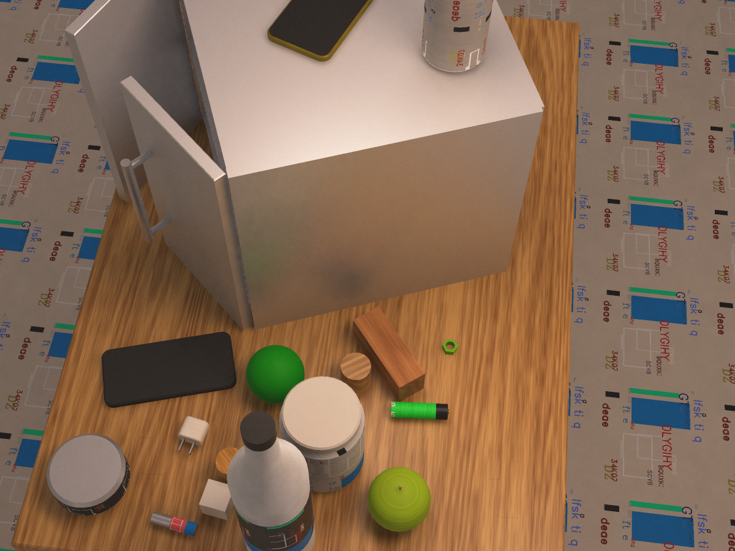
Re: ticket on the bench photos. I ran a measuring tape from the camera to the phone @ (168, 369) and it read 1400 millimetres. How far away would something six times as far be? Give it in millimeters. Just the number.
8400
